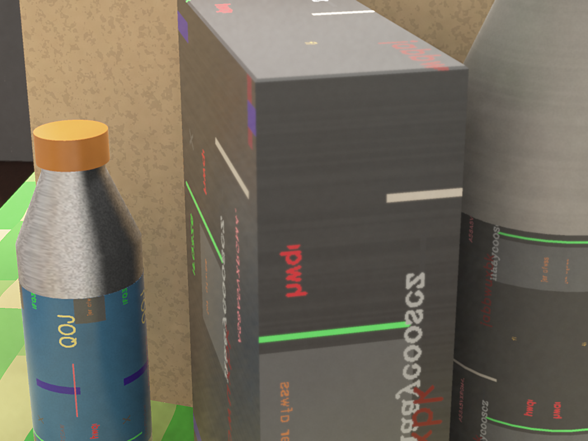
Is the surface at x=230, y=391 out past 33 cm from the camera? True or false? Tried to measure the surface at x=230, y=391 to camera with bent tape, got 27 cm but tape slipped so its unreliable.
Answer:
true
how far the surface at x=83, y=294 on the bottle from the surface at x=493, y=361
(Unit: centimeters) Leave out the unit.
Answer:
17
